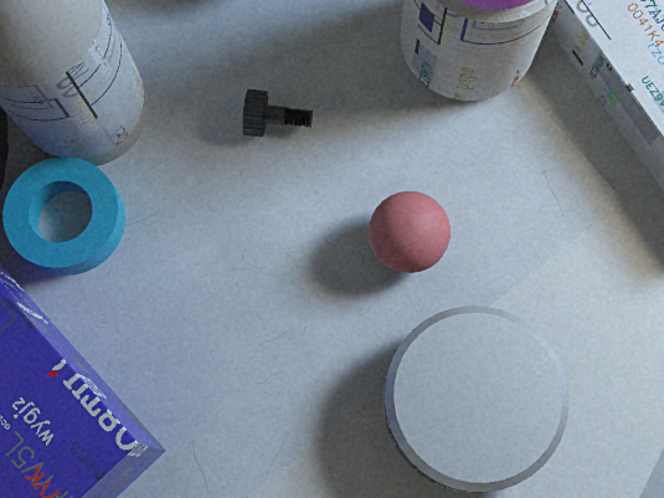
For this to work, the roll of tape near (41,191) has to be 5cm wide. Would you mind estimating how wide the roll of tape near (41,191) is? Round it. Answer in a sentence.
I'd say 6cm.

